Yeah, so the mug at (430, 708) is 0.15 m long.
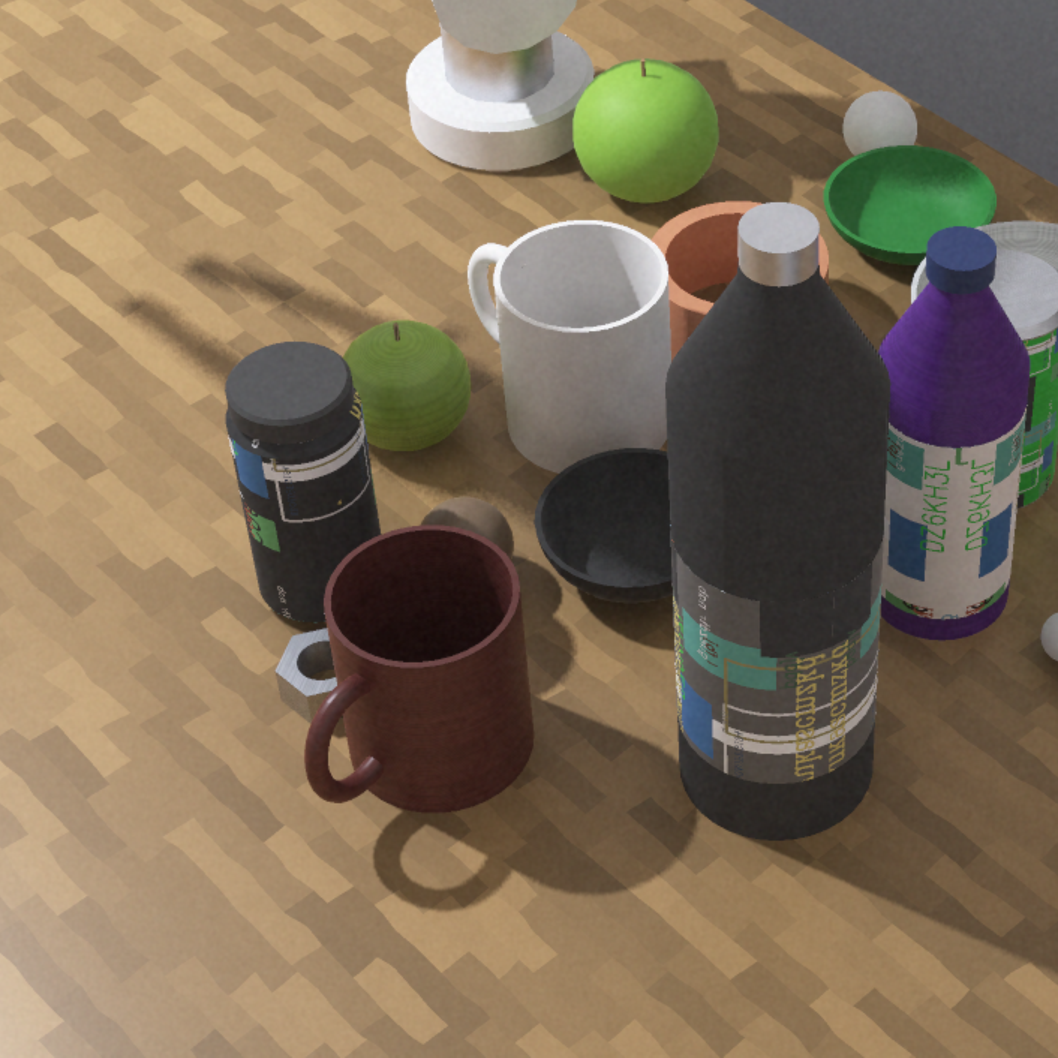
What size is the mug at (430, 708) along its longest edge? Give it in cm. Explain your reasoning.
True size = 15.0 cm, as given
Answer: 15.0 cm
